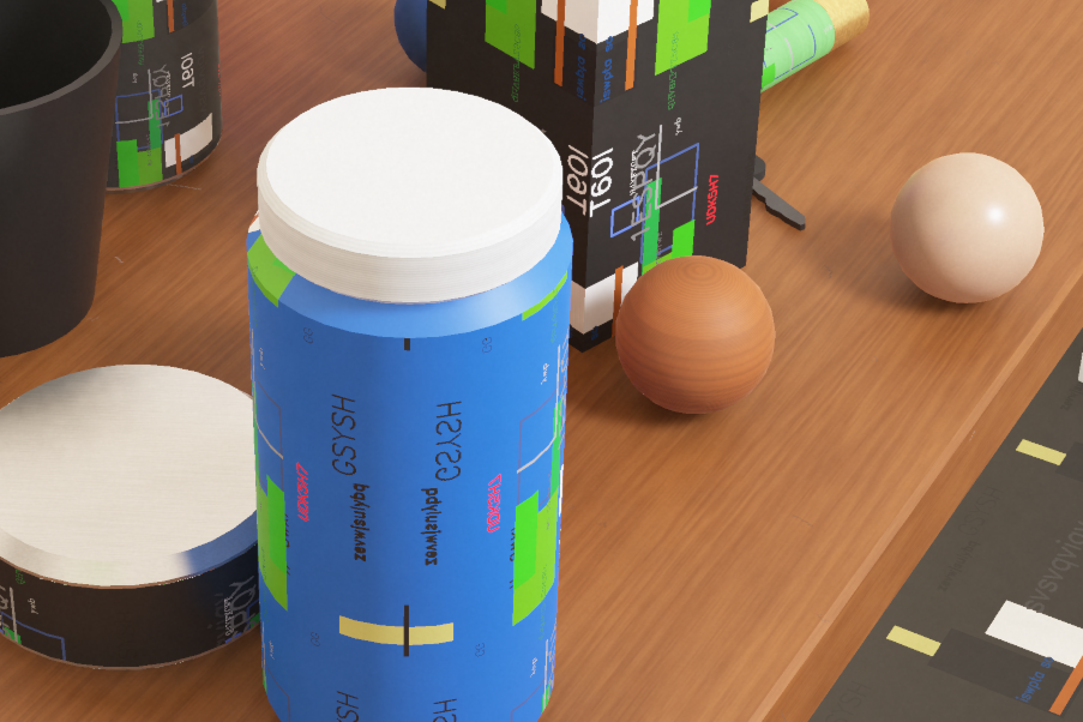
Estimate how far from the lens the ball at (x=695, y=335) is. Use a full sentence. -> The range from the camera to the ball at (x=695, y=335) is 72 cm.
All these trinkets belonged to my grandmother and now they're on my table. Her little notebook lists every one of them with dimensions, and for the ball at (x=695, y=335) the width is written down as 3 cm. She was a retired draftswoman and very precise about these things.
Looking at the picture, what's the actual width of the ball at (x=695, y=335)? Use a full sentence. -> The span of the ball at (x=695, y=335) from edge to edge is 3 cm.
